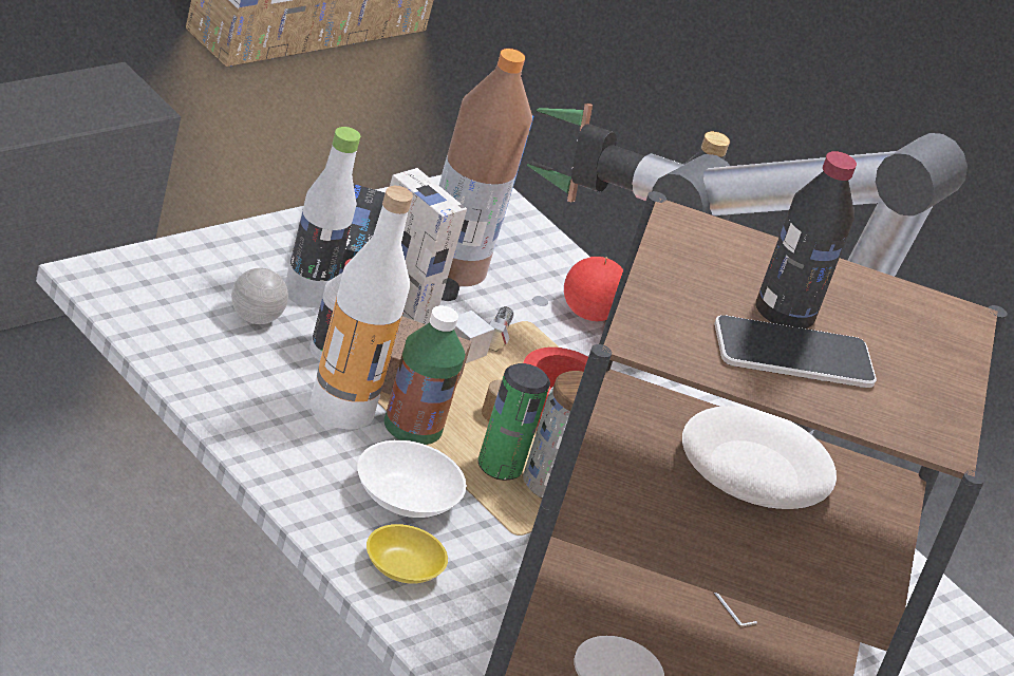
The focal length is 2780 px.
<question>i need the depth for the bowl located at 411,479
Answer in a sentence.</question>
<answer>I'd estimate 311 centimeters.</answer>
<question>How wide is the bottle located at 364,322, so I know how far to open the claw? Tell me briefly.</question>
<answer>8 centimeters, roughly.</answer>
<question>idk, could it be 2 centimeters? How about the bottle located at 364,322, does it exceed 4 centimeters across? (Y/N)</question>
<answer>Y</answer>
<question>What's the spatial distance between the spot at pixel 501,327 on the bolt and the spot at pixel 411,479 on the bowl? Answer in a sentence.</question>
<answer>I get 30 centimeters.</answer>
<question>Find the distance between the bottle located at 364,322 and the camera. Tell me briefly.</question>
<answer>Depth: 307 centimeters.</answer>
